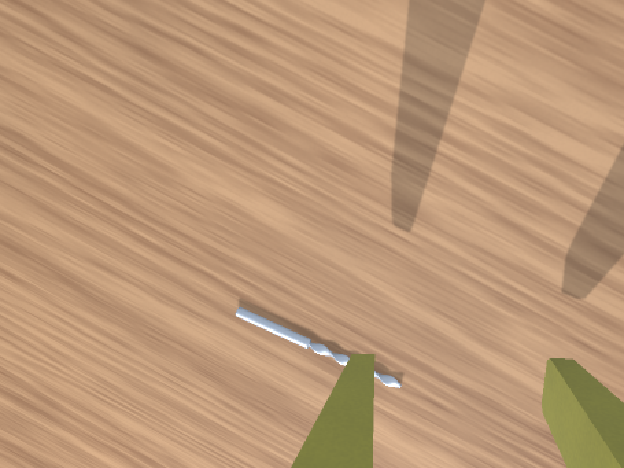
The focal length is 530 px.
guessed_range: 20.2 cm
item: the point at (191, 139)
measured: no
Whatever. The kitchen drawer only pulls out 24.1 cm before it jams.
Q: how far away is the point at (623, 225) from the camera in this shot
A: approximately 11.6 cm
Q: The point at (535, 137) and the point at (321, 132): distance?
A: approximately 5.2 cm
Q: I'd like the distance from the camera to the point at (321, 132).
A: approximately 13.5 cm
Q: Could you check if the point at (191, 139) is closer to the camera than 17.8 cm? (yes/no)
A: yes
